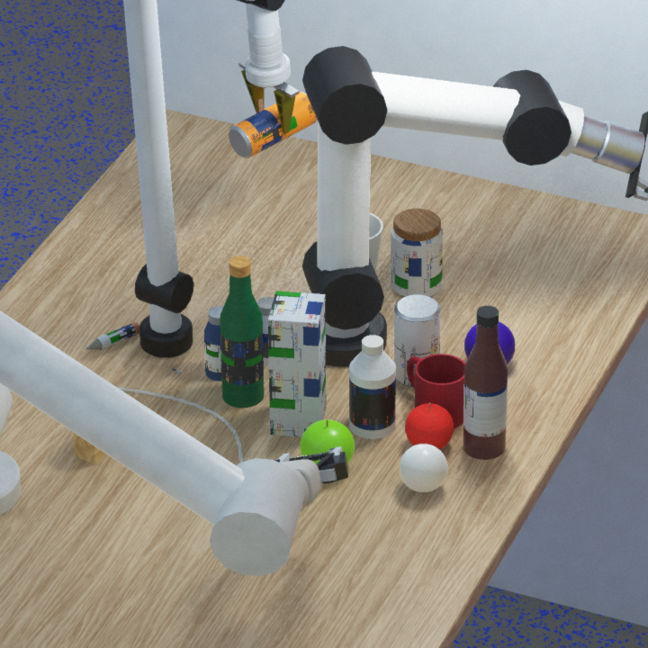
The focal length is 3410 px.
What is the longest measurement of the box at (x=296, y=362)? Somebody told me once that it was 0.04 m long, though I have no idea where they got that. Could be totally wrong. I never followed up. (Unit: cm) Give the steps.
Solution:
Depth ≈ 475.8 cm
Opposite edges: (297, 292), (297, 436)
Apparent size = 436 - 292 = 144 px
Real size = depth × apparent size / focal length = 475.8 × 144 / 3410 = 20.1 cm
